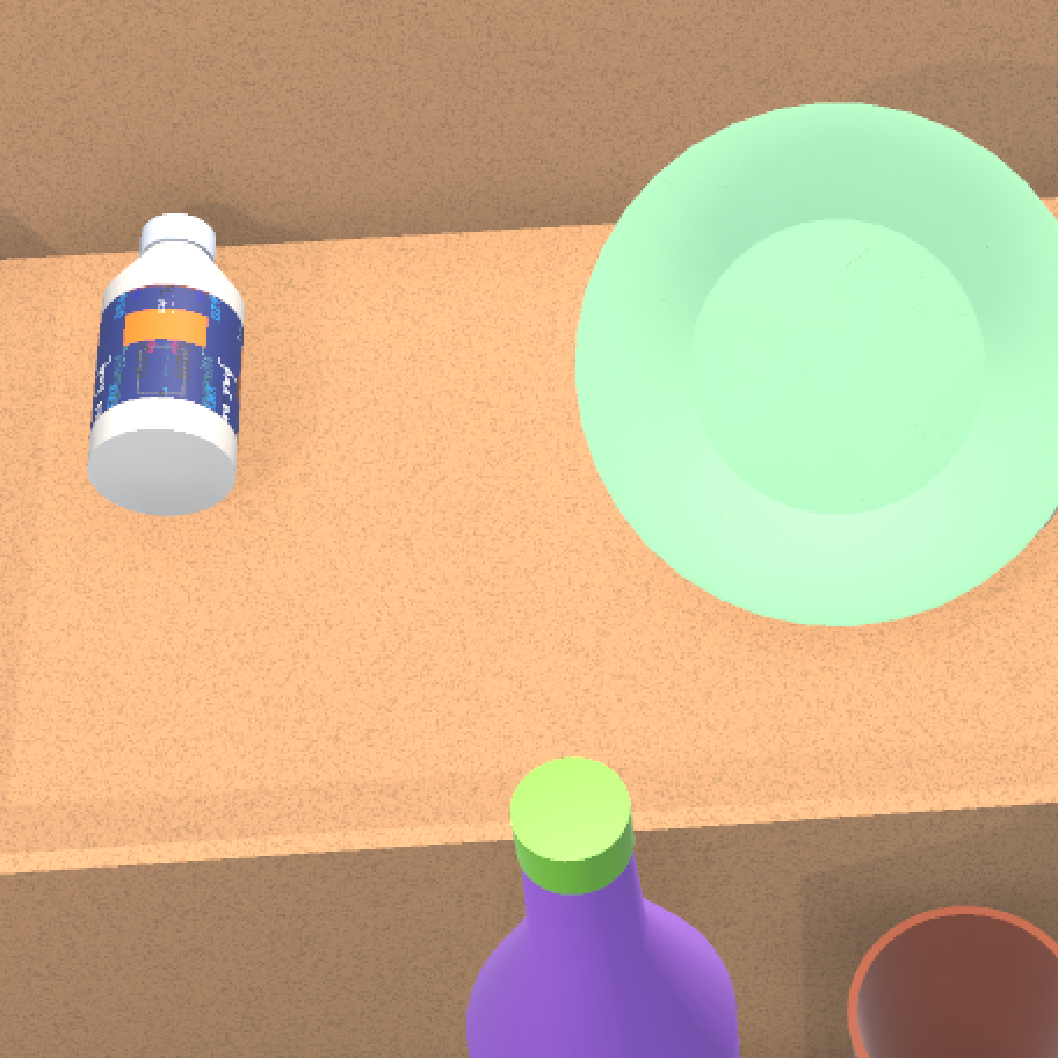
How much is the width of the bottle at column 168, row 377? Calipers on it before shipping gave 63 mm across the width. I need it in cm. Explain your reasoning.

True span = 6.3 cm (as stated)
Answer: 6.3 cm
